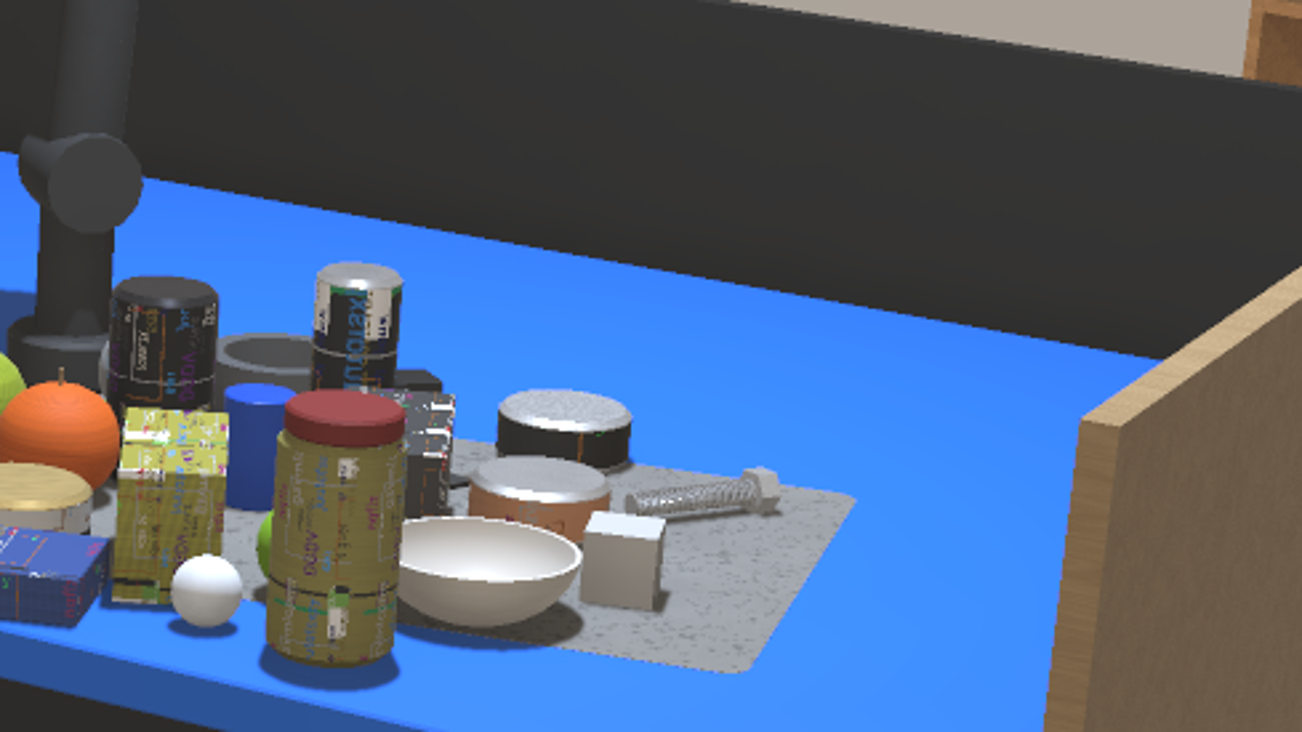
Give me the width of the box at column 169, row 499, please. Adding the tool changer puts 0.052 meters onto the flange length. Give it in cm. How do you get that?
Distance from the camera ≈ 246.8 cm
Opposite edges: (117, 504), (223, 510)
Span in the image = √((223 − 117)² + (510 − 504)²) = 106 px
Focal length ≈ 4420 px
True span = distance from the camera × span in the image / focal length = 246.8 × 106 / 4420 = 5.9 cm
